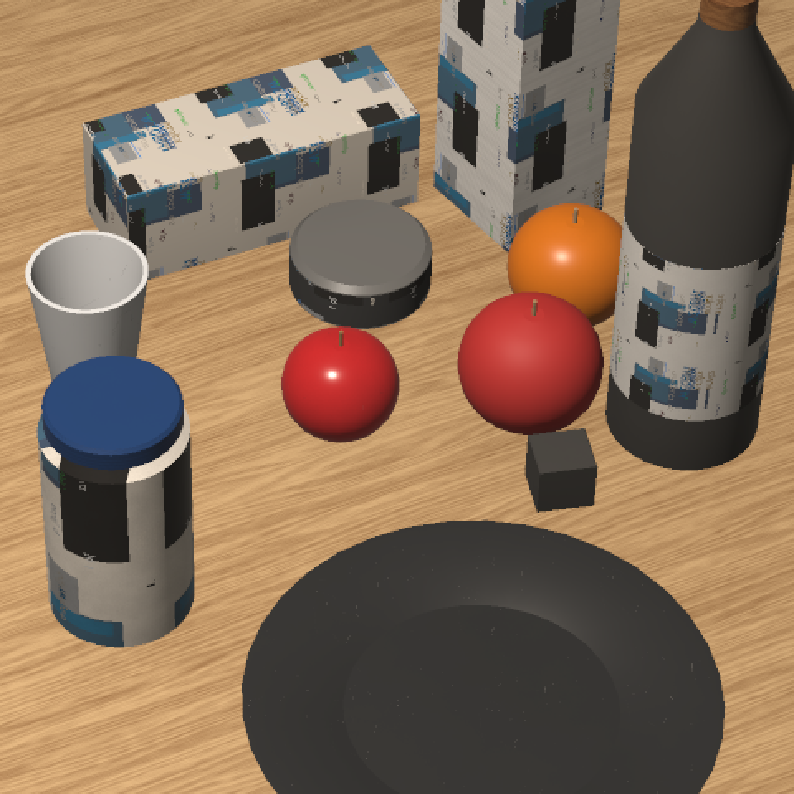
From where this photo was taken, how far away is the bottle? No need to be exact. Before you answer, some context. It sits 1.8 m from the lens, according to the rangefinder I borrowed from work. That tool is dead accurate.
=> 1.8 m
